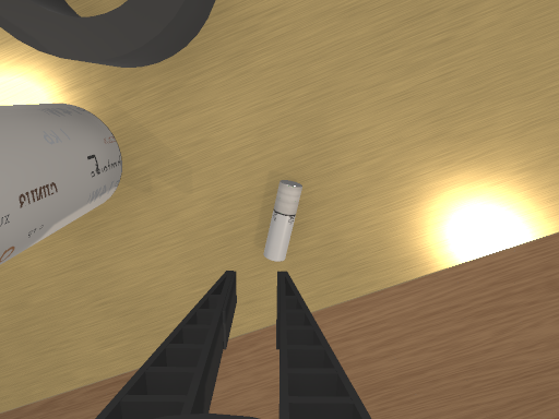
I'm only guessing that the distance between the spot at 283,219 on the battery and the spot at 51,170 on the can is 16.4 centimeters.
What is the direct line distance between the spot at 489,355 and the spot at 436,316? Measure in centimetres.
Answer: 22.4 centimeters
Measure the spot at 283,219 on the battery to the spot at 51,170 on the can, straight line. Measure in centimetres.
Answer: 12.3 centimeters
